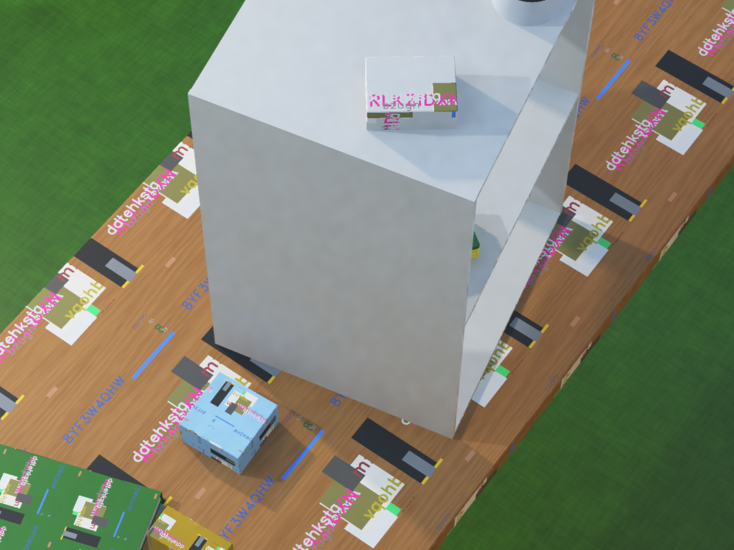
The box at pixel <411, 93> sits 2.14 m from the camera.
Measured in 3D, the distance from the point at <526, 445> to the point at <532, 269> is 0.9 m.
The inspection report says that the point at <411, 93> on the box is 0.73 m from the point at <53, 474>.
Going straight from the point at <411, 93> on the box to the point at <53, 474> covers 0.73 m.
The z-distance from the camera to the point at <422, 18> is 2.35 m.
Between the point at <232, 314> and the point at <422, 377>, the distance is 0.26 m.
